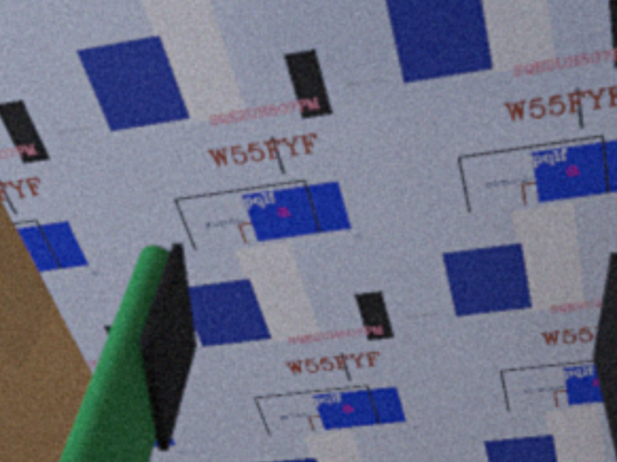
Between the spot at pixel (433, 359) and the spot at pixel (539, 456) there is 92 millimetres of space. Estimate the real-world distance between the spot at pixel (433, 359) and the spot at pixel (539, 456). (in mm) I get 92mm.
